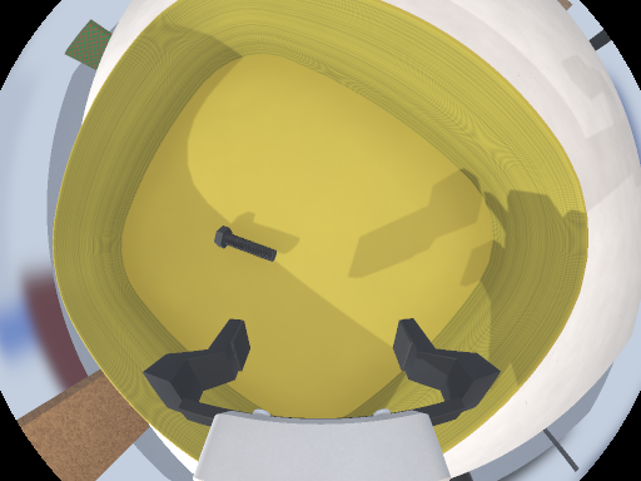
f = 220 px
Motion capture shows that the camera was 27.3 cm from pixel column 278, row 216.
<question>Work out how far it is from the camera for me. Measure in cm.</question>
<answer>27.3cm</answer>
